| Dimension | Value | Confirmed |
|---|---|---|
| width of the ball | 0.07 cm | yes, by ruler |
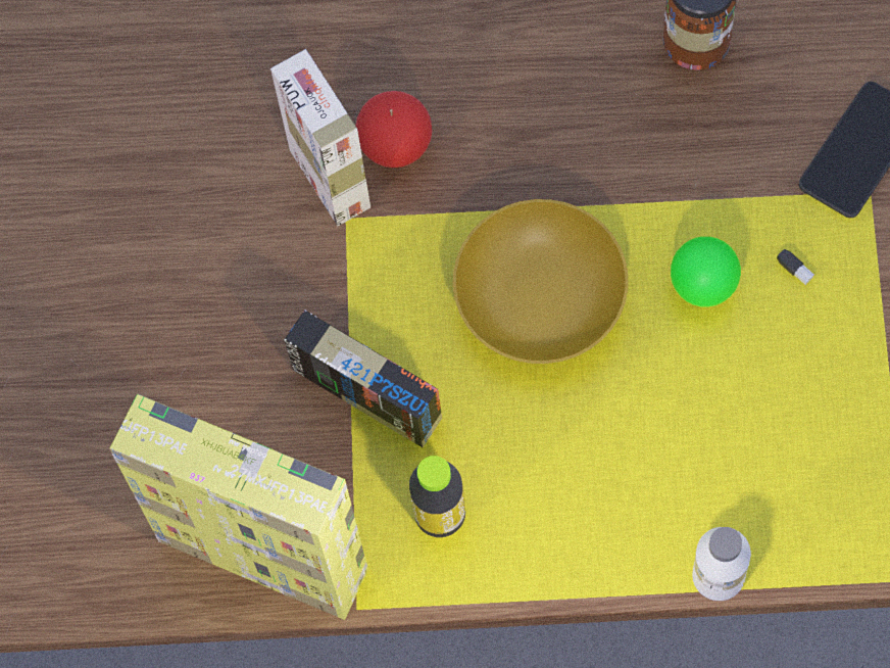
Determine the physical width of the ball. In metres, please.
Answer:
About 0.07 m, going by the photo. Is 0.07 cm a typo?
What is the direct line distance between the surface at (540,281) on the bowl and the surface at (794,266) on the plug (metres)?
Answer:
0.25 m
